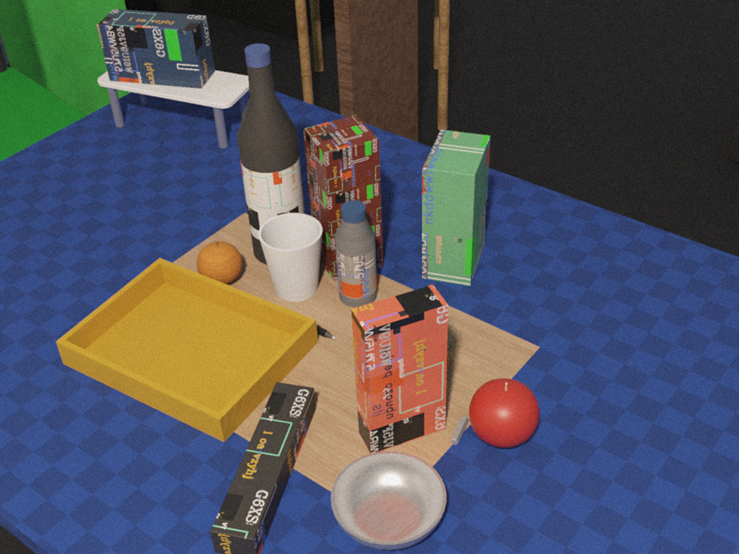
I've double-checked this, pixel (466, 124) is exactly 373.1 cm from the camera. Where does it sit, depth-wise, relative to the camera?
373.1 cm
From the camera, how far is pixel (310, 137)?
158.4 cm
